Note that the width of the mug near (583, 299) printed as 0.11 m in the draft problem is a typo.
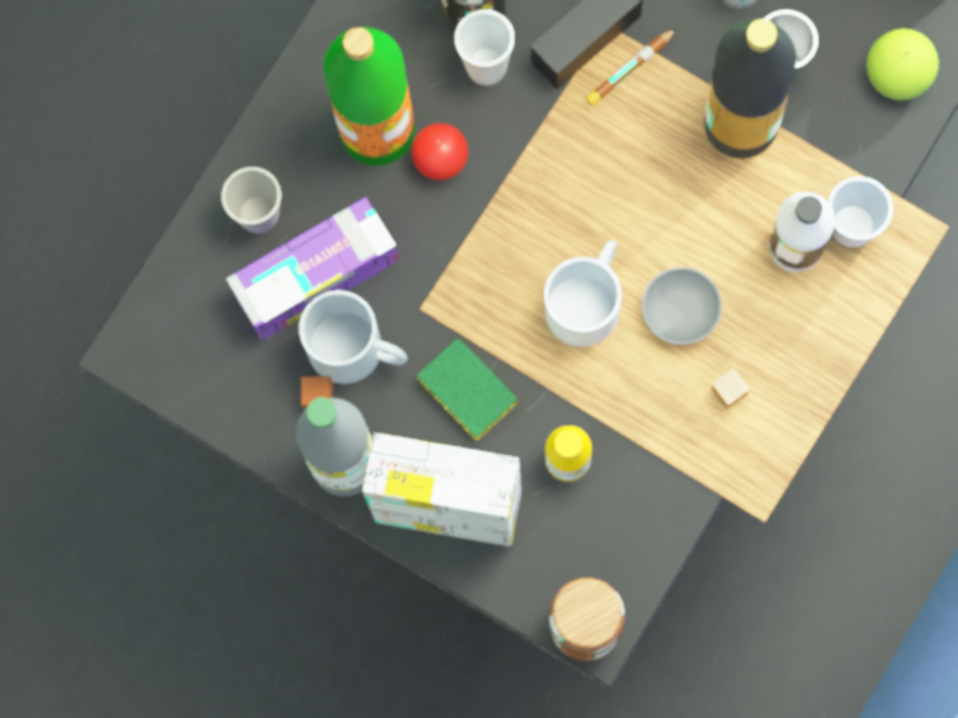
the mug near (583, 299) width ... 0.09 m
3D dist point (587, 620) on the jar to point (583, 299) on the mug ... 0.4 m
